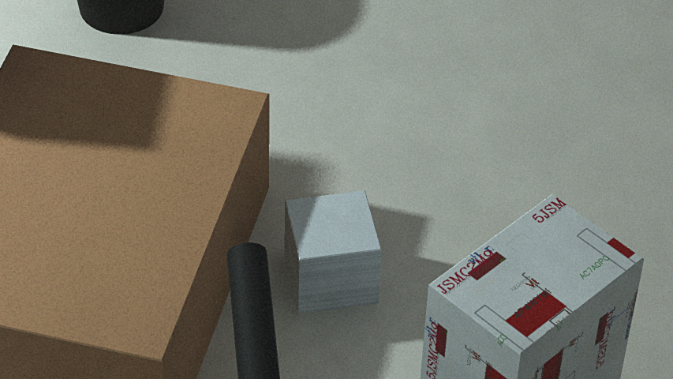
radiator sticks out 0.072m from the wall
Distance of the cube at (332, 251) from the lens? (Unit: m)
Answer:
The depth at the cube at (332, 251) is 1.232m.
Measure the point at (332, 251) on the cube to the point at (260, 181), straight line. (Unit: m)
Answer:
The Euclidean distance from the point at (332, 251) on the cube to the point at (260, 181) measures 0.093m.
